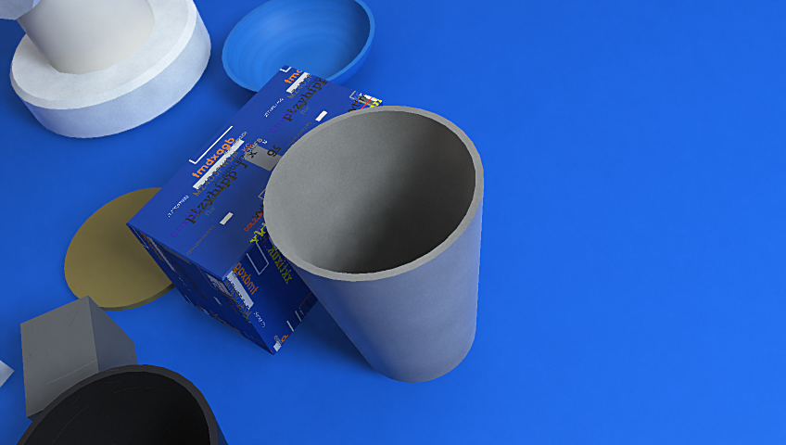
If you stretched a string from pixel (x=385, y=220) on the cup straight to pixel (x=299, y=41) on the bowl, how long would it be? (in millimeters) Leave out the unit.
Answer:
217
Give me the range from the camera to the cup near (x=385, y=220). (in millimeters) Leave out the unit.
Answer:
347
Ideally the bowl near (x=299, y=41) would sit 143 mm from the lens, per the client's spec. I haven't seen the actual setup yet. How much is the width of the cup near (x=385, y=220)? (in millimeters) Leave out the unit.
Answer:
79
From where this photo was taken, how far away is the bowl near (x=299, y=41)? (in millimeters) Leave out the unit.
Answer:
513
